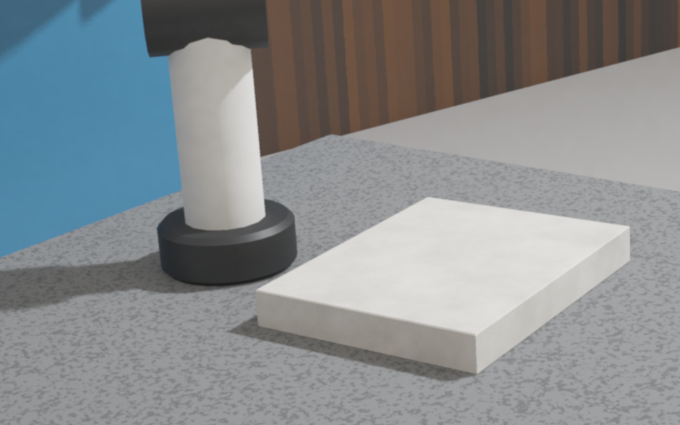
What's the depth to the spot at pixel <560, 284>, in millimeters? 932 millimeters
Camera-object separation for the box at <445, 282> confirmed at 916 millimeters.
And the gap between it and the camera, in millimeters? 916 millimeters
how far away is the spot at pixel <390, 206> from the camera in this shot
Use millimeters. 1144 millimeters
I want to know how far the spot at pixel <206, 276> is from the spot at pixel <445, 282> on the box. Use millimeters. 176 millimeters
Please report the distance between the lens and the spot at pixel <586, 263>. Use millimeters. 944 millimeters
